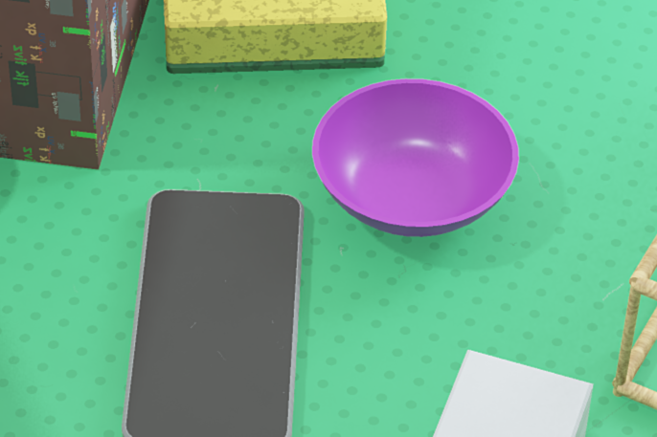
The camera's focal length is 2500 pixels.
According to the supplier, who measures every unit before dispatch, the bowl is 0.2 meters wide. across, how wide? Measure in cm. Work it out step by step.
Actual span ≈ 20.0 cm (given)
There's nothing to calculate: the width is 20.0 cm.
